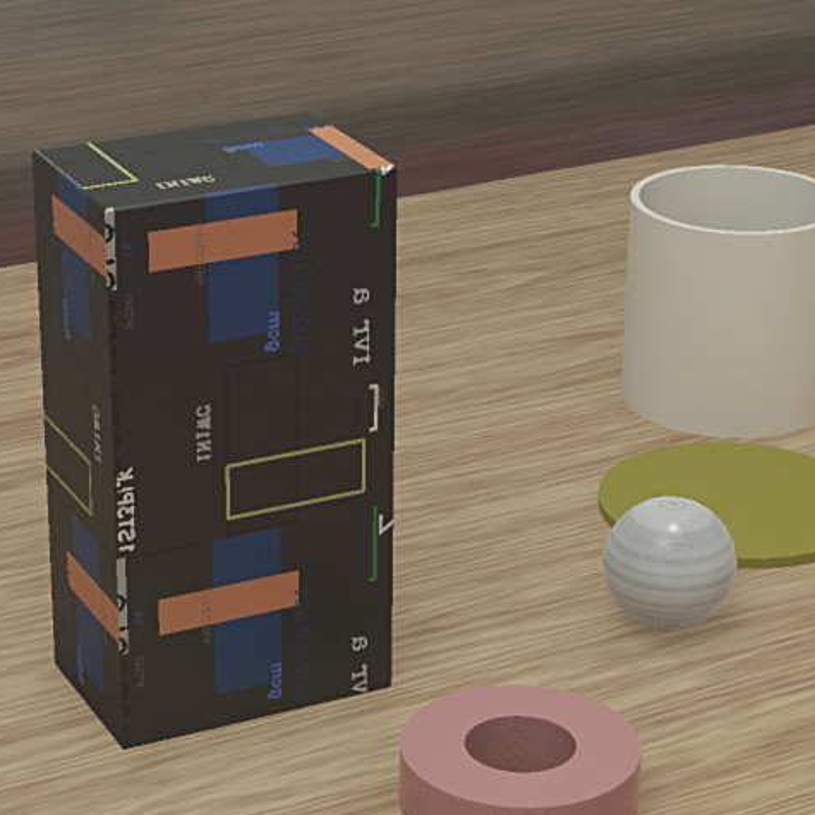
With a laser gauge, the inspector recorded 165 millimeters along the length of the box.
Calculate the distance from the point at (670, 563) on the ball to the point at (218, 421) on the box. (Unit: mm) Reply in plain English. Measured point to point, the point at (670, 563) on the ball and the point at (218, 421) on the box are 150 millimeters apart.
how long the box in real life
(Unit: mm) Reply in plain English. The overall length of the box works out to 165 millimeters.
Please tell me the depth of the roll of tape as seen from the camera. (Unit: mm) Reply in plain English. Seen from the camera, the roll of tape lies at a depth of 736 millimeters.
